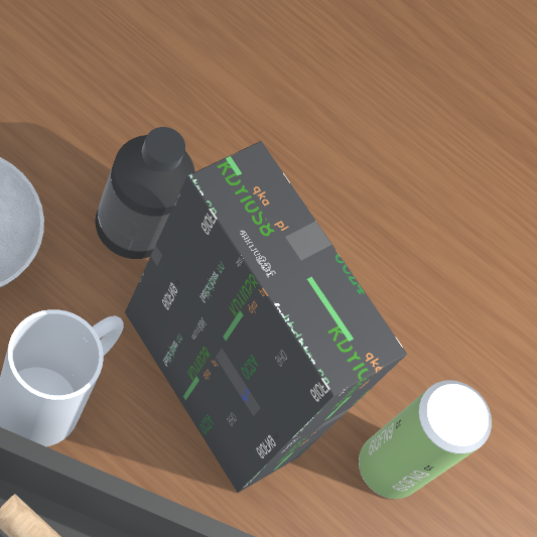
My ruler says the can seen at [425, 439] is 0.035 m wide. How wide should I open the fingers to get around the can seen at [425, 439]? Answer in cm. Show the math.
Real span ≈ 3.5 cm, as given
There's nothing to calculate: the width is 3.5 cm.
